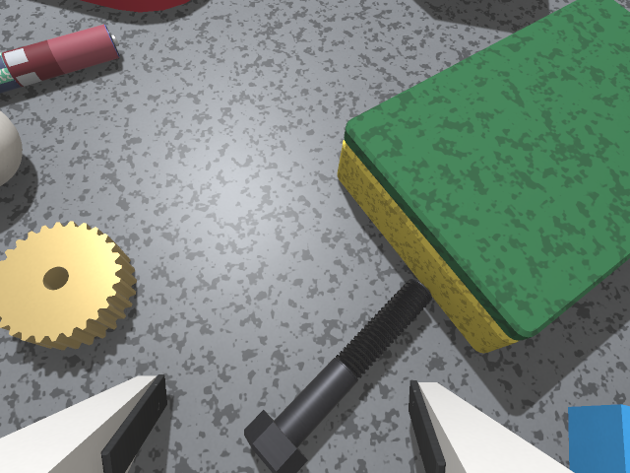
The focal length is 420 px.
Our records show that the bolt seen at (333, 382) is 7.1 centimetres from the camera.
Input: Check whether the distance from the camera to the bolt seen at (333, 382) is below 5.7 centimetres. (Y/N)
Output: N
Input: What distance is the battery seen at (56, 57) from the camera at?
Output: 9.8 centimetres
